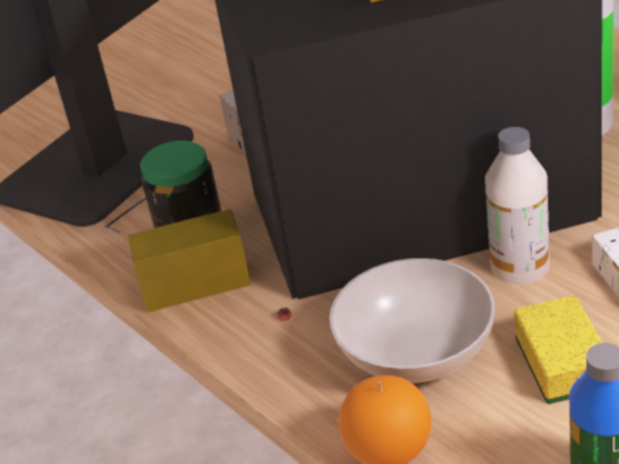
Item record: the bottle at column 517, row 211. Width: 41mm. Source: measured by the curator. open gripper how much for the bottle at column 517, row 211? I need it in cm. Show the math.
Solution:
Real span ≈ 4.1 cm (given)
There's nothing to calculate: the width is 4.1 cm.
